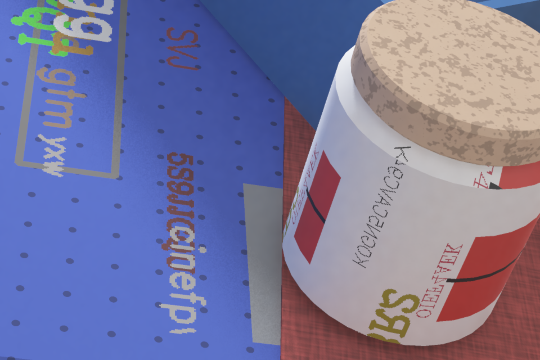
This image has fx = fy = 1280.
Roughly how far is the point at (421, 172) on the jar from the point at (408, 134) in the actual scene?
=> approximately 0.013m
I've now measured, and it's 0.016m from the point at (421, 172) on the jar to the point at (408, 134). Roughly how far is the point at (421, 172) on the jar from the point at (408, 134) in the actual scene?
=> 0.016m
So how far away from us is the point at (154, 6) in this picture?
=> approximately 0.738m
